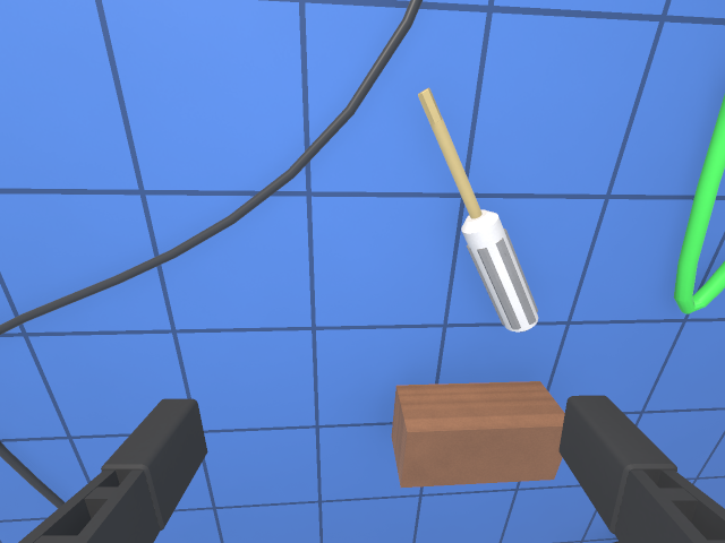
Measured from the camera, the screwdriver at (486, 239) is 12.4 cm away.
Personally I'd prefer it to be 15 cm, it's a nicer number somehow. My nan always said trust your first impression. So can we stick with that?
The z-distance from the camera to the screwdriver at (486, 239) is 12.4 cm.
